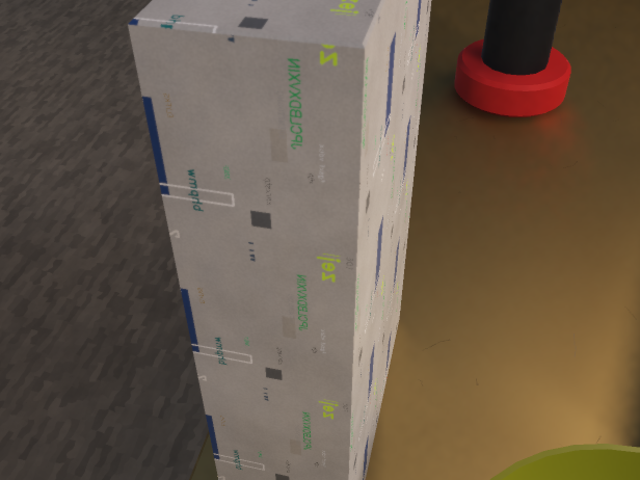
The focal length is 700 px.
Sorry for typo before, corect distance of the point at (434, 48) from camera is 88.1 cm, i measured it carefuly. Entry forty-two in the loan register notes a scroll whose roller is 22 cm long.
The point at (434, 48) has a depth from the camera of 88.1 cm.
